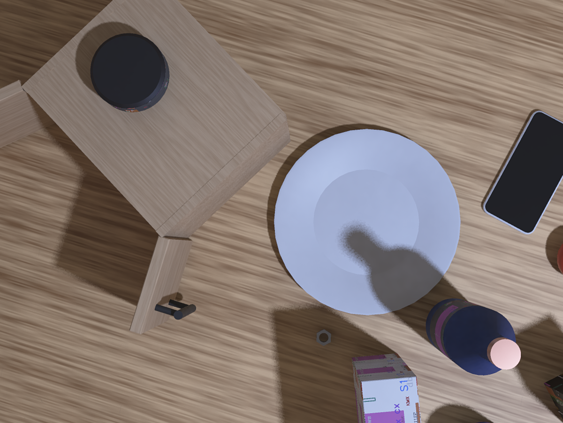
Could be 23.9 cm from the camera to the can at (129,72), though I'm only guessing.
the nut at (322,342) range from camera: 112.7 cm.
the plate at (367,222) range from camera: 113.8 cm.
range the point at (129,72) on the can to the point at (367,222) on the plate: 39.1 cm.
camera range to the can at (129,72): 93.2 cm.
